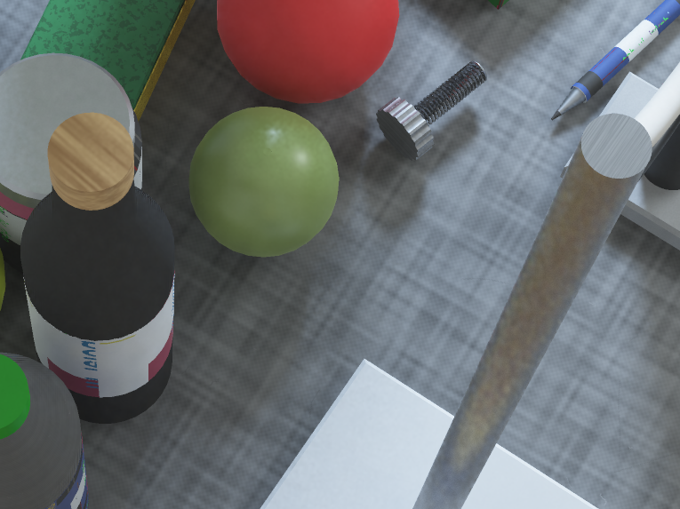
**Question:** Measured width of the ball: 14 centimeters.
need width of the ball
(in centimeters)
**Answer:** The ball has a width of 14 centimeters.

